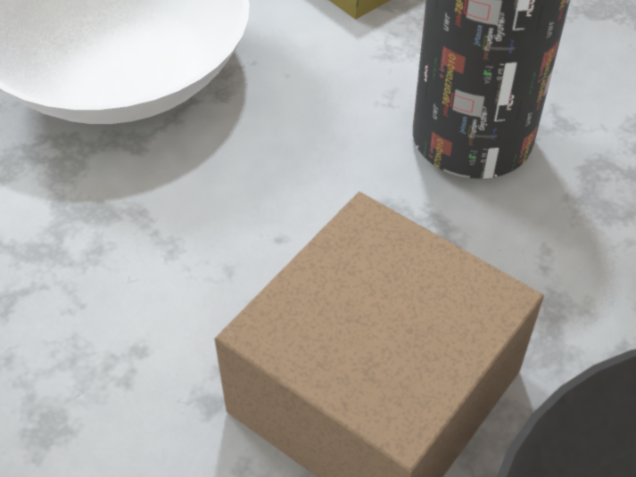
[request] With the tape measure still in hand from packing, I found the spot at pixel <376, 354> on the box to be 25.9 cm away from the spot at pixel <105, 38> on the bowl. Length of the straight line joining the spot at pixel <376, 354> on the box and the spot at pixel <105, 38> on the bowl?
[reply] I get 25.9 cm.
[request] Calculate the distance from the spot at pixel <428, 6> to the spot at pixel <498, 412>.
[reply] Straight line: 16.2 cm.
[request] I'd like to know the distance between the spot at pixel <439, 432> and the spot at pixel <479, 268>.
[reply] 6.6 cm
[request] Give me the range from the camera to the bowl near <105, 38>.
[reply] 48.8 cm.
